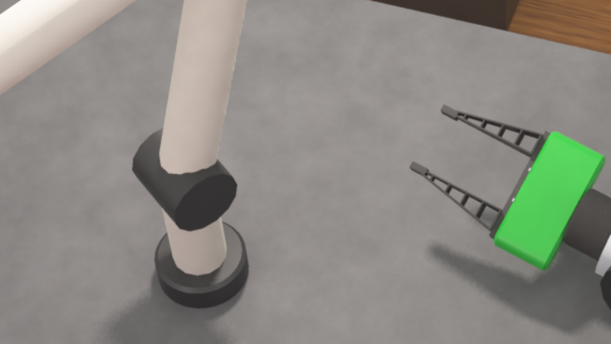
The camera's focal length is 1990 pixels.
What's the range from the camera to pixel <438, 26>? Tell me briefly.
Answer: Somewhere near 2.22 metres.
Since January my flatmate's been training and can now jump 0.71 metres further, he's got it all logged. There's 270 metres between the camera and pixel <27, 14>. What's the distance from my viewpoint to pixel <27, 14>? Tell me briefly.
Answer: 270 metres can't be right. It looks like about 1.63 metres.
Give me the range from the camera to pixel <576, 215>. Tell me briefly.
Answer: Estimated at 1.91 metres.
